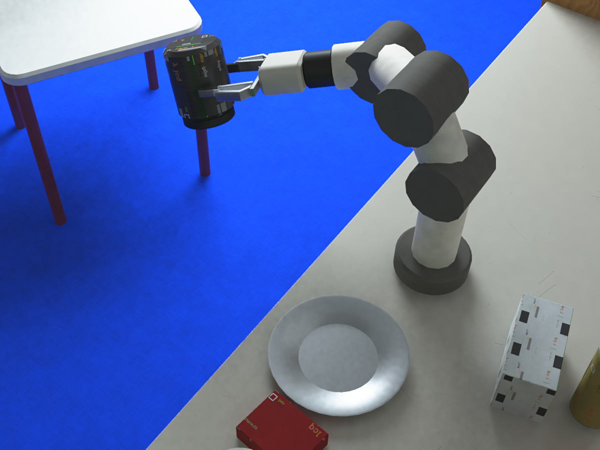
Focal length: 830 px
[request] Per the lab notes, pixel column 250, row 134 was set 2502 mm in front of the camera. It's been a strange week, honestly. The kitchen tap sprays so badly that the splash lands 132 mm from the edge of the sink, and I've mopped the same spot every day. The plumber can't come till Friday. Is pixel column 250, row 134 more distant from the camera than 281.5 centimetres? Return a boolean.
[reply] false
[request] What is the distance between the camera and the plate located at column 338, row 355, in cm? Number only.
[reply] 120.8
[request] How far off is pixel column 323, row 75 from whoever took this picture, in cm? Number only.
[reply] 128.9
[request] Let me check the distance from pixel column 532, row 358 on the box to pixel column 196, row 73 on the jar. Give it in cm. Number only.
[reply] 66.2
